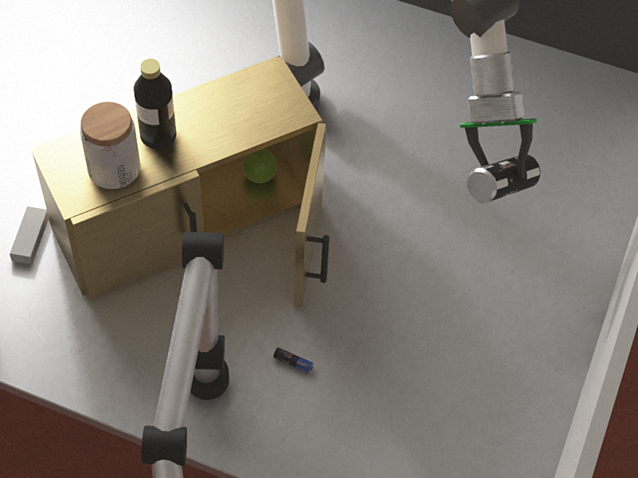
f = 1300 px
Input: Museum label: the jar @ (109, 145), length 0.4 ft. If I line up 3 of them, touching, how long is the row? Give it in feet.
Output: 1.2 ft
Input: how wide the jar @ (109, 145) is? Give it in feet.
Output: 0.2 ft
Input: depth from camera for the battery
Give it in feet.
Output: 6 ft
